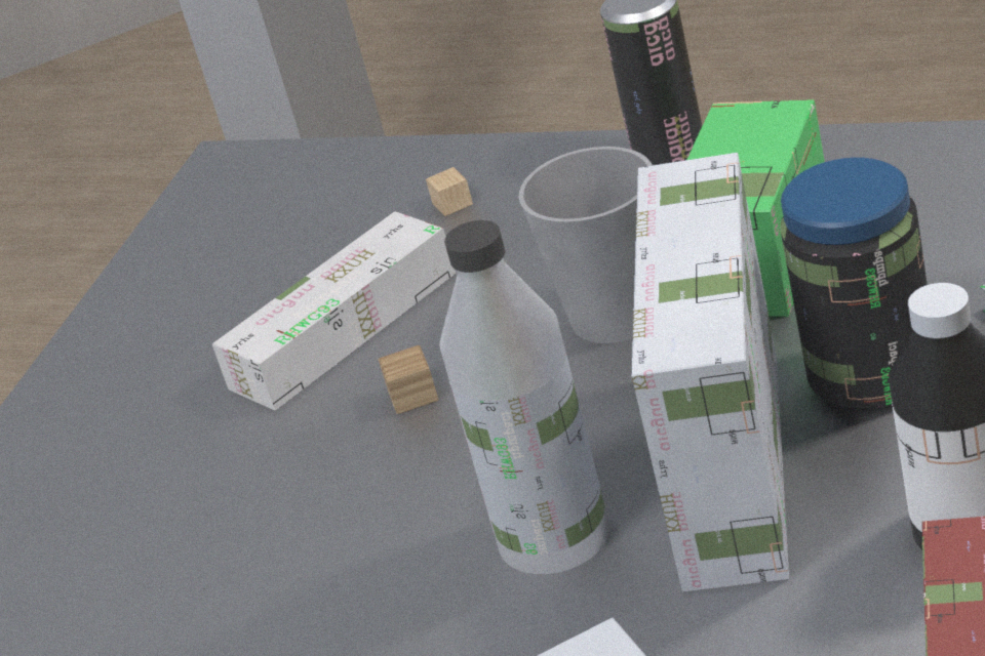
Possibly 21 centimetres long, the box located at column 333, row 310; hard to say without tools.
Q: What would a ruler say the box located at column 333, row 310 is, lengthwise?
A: 18 centimetres
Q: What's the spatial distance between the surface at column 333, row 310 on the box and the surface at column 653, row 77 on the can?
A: 27 centimetres
